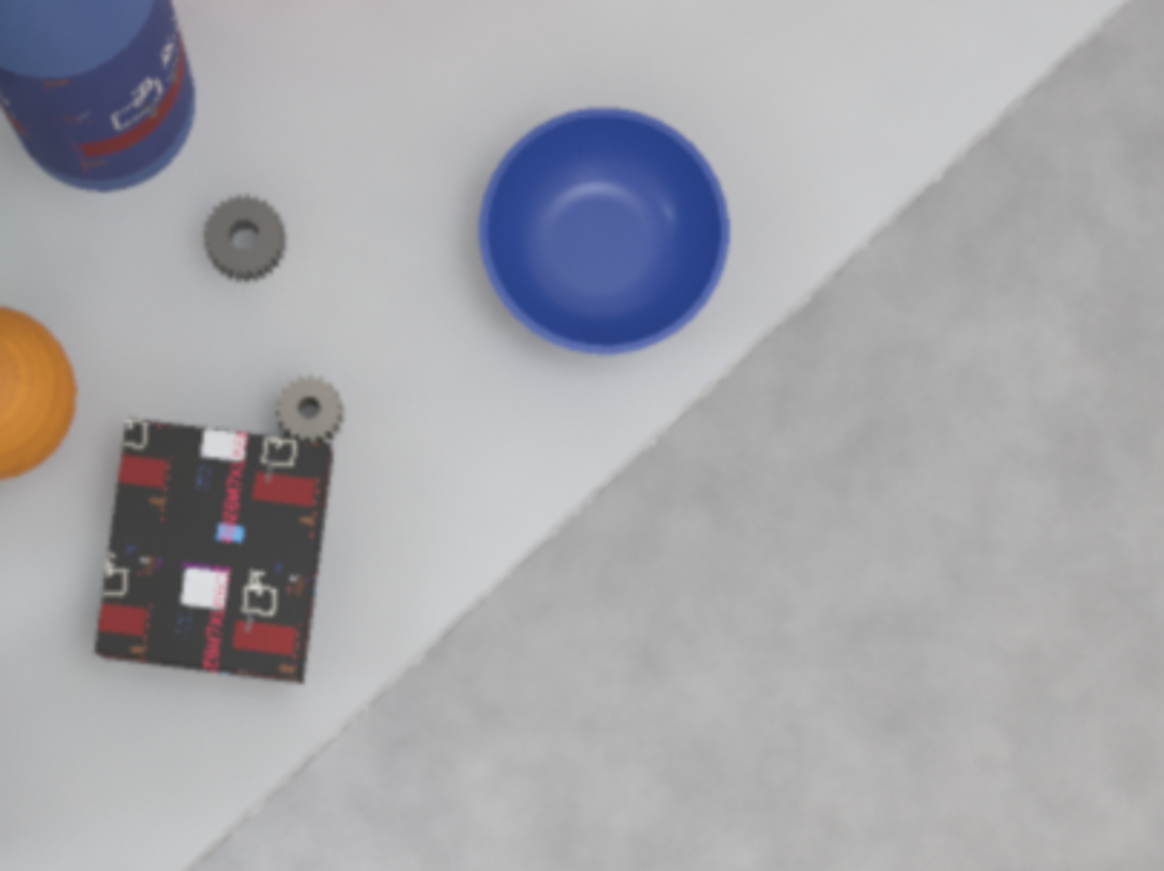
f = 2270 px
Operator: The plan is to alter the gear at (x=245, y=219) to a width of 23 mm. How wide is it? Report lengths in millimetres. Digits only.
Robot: 28
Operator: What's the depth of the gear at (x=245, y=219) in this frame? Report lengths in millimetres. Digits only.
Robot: 792
